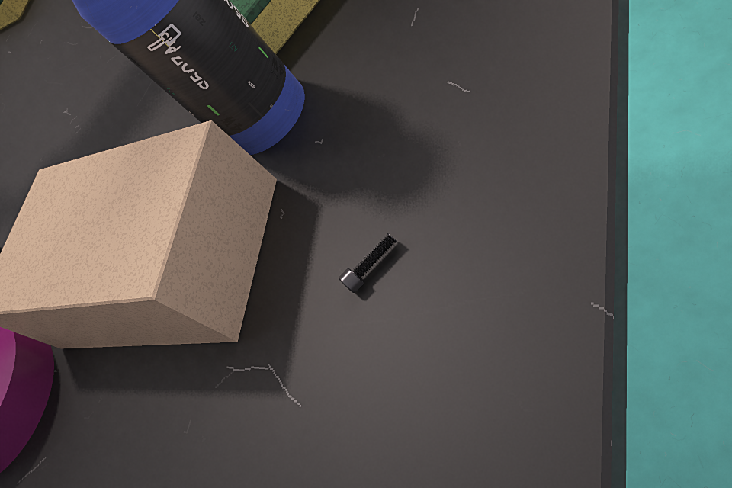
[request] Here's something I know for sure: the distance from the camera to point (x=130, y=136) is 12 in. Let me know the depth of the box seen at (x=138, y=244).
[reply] 7.4 in.
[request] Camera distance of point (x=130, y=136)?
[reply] 12 in.
